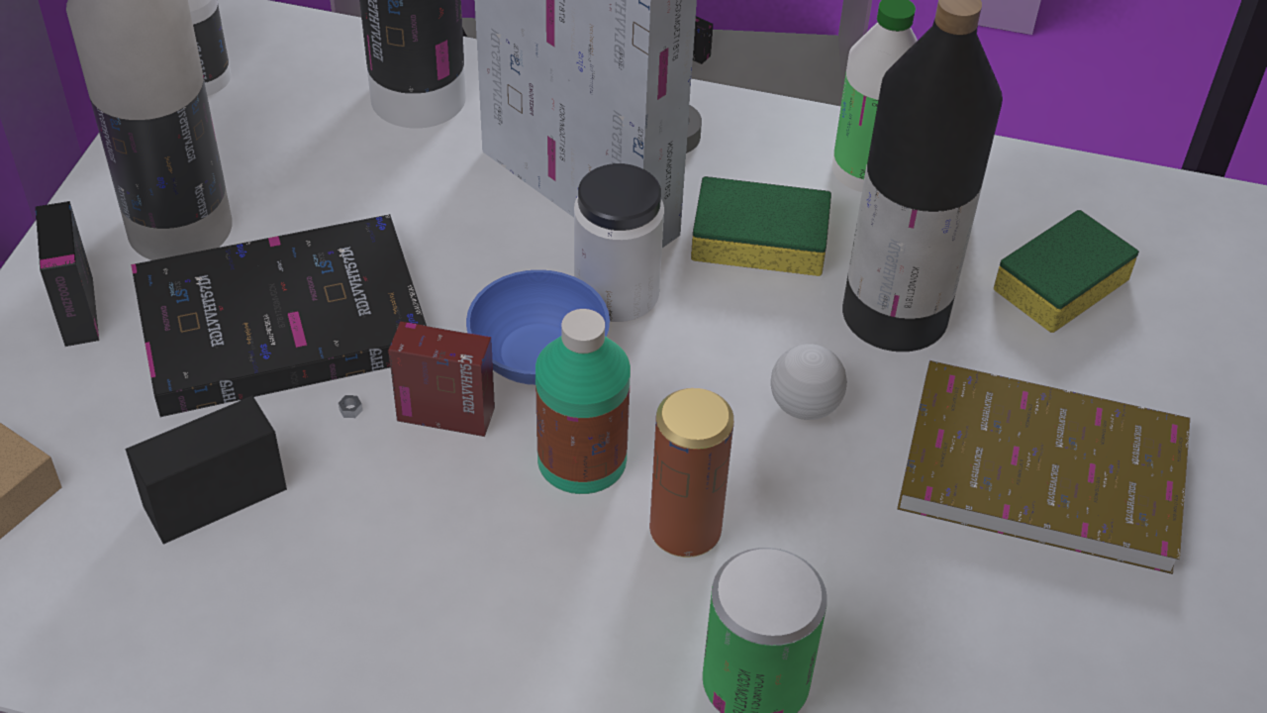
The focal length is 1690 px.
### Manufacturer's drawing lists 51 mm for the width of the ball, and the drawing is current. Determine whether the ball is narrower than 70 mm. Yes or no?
yes

